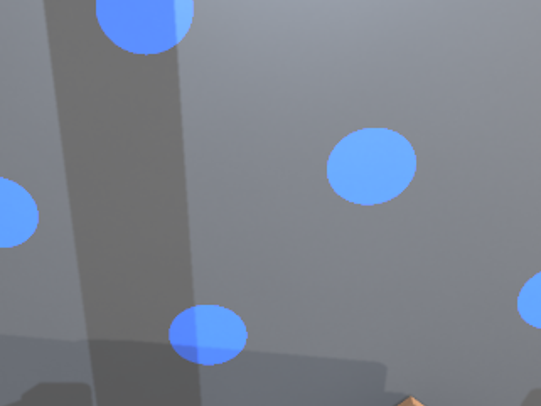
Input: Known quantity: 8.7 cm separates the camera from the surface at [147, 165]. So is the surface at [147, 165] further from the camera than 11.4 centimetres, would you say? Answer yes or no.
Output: no
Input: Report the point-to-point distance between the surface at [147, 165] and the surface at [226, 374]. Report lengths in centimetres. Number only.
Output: 3.2
